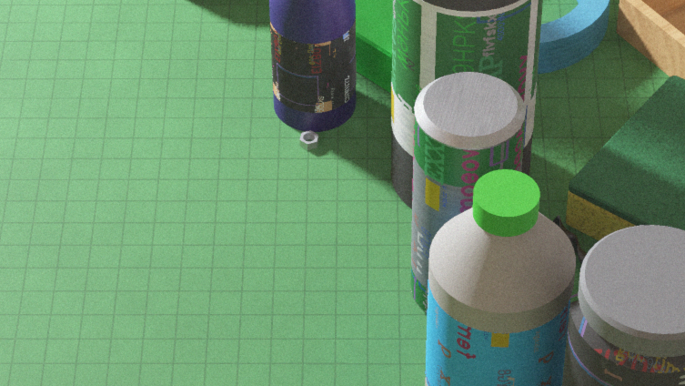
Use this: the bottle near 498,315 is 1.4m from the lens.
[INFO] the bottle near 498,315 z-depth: 1.4m
